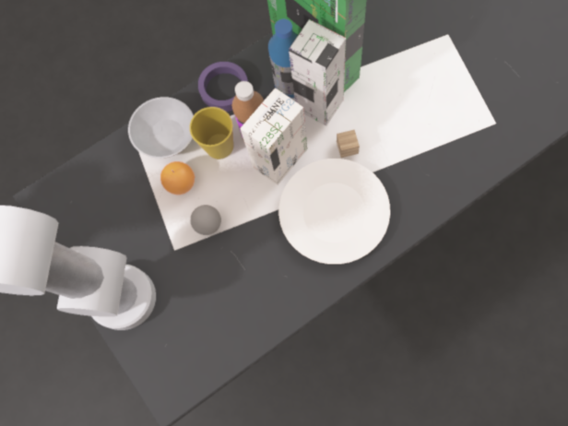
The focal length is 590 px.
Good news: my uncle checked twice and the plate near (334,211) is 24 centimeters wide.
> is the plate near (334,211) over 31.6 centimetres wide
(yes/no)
no
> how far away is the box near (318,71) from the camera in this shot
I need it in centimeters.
115
